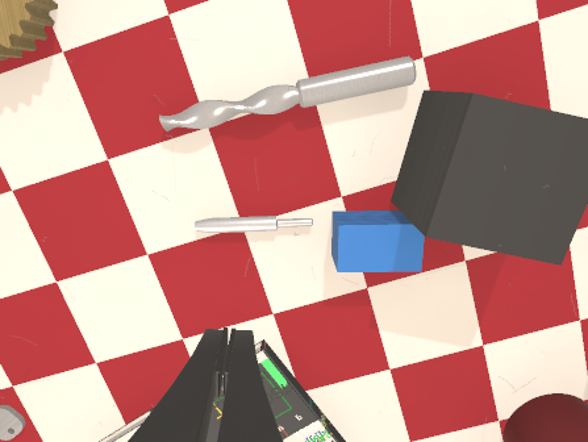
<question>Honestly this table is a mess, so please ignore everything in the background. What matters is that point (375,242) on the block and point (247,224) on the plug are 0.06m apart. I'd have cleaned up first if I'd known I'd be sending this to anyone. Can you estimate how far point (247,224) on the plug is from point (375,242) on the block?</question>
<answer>0.06m</answer>
